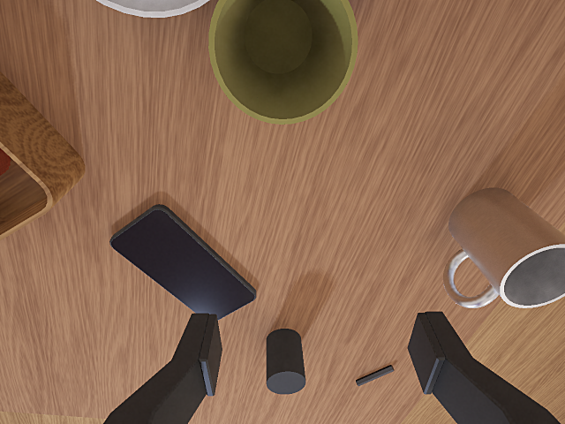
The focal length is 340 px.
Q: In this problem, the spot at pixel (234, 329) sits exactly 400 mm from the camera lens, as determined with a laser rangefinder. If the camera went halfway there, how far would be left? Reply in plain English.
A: That comes to 200 mm.
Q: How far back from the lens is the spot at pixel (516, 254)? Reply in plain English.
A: It's 251 mm away.
